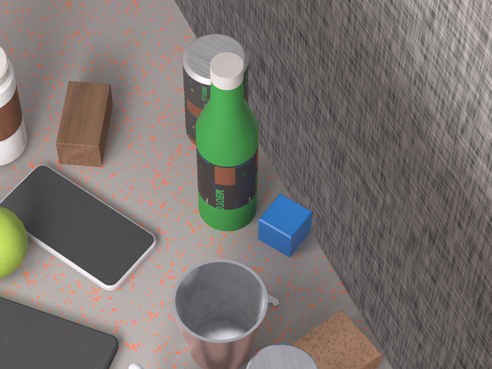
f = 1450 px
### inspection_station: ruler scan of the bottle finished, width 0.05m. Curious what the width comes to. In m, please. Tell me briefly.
0.05m

